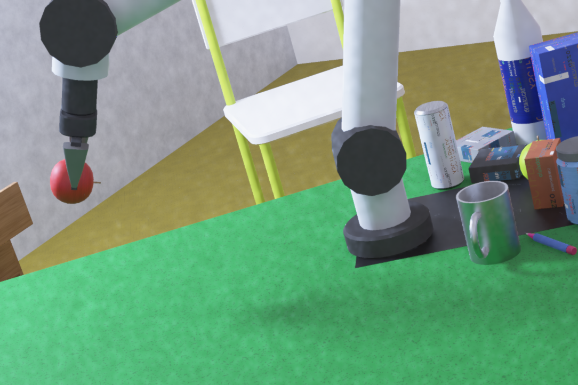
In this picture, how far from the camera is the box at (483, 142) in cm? 191 cm
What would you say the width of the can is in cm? 5 cm
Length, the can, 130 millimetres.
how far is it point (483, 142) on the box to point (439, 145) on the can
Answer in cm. 13 cm
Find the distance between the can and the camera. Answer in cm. 166 cm
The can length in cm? 13 cm
